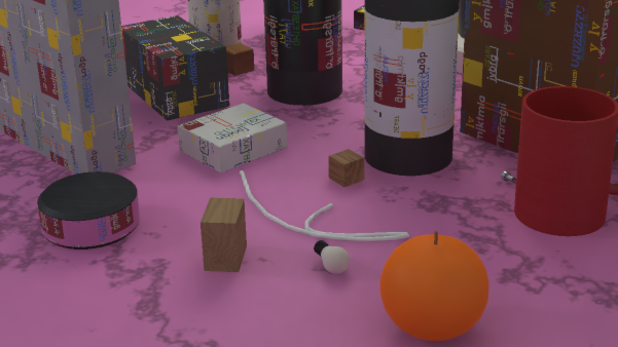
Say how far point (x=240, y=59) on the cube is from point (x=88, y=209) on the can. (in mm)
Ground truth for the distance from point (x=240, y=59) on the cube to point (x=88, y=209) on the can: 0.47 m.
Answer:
You said it's 470 mm.
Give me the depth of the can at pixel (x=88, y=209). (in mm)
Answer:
The camera is 928 mm from the can at pixel (x=88, y=209).
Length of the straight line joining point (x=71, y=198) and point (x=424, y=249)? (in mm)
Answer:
It comes to 369 mm.
